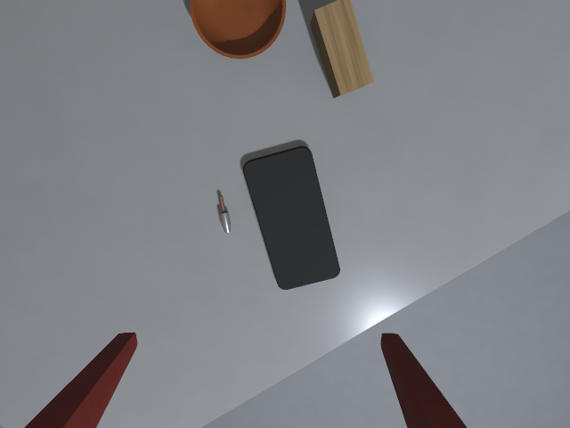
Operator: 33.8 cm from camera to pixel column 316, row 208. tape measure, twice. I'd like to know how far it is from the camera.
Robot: 33.8 cm.
